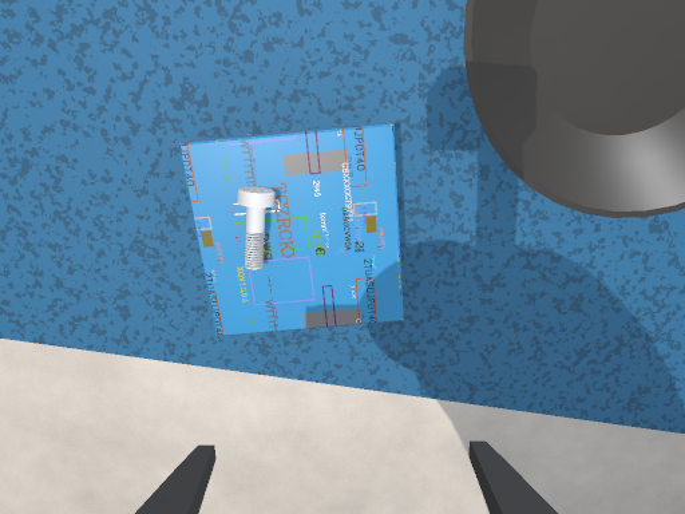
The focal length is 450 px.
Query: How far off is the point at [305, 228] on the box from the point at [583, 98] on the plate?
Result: 14 cm.
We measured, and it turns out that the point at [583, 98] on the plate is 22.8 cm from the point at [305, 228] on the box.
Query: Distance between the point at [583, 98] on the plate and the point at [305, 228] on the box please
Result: 22.8 cm.
